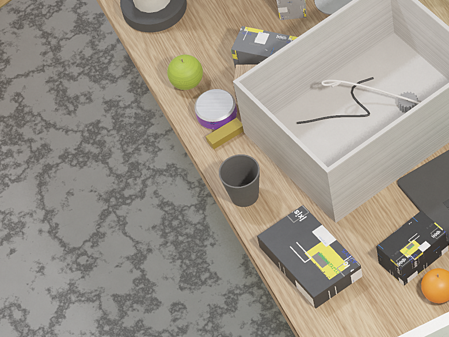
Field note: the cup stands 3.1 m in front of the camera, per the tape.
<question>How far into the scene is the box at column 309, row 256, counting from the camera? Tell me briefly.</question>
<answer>That's 3 m.</answer>
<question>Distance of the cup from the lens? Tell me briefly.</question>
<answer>3.1 m from the camera.</answer>
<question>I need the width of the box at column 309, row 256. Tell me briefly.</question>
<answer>0.1 m</answer>
